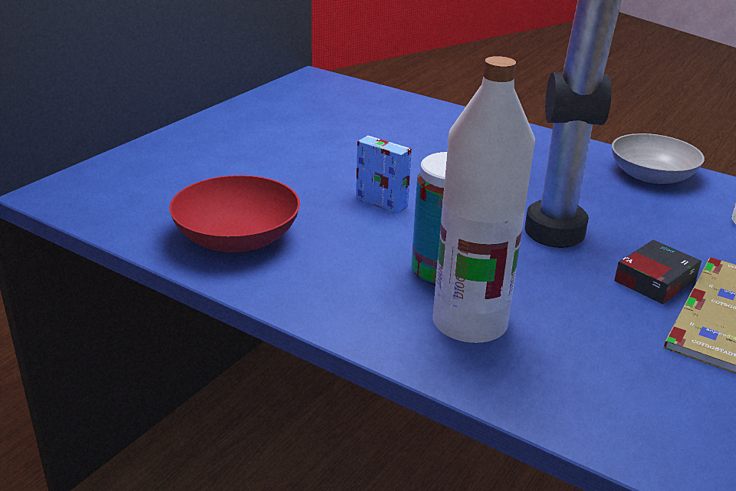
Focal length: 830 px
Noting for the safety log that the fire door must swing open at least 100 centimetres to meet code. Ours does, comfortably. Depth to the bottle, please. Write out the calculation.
Physical span ≈ 8.6 cm
Opposite edges: (443, 193), (525, 205)
Apparent span = √((525 - 443)² + (205 - 193)²) = 83 px
Distance from the camera = focal length · physical span / apparent span = 830 · 8.6 / 83 = 86.0 cm
